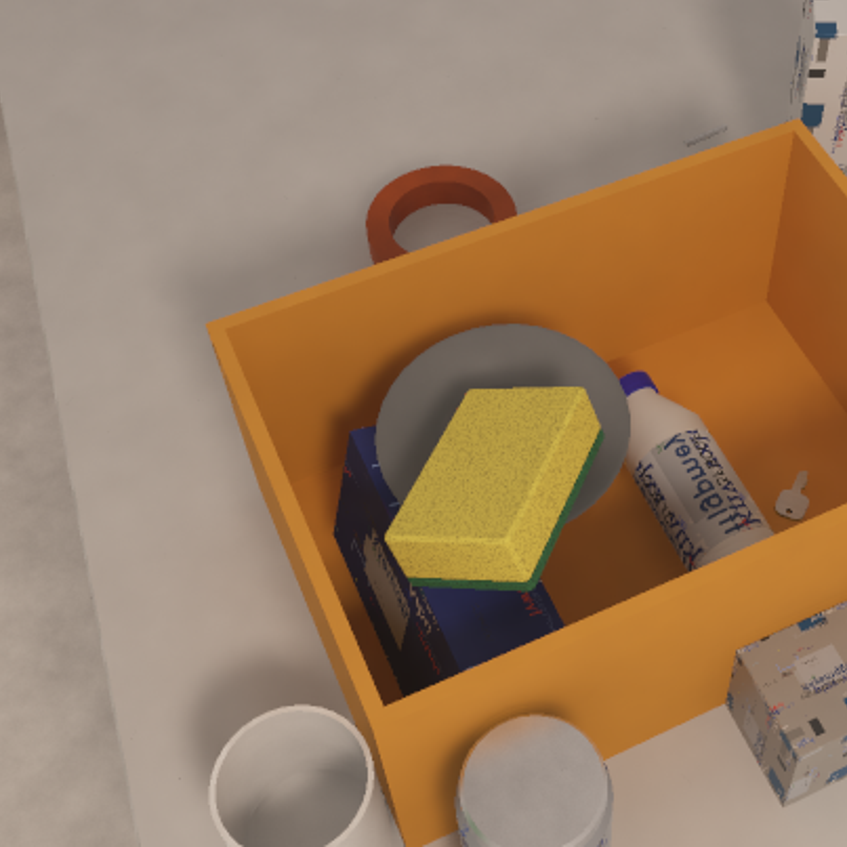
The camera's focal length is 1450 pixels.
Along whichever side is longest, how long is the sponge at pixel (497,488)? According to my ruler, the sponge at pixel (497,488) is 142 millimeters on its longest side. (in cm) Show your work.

Actual size ≈ 14.2 cm (your figure)
So the length is 14.2 cm.
